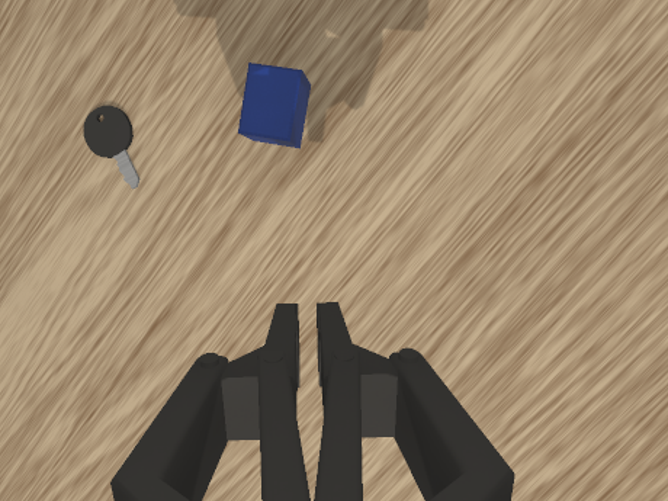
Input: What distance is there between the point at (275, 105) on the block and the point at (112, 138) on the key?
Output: about 0.094 metres
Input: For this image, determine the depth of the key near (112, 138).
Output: about 0.239 metres
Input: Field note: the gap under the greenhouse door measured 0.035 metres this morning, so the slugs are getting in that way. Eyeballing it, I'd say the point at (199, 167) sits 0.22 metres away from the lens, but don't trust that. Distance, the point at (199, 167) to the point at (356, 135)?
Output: about 0.079 metres
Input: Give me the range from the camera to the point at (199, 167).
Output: about 0.239 metres
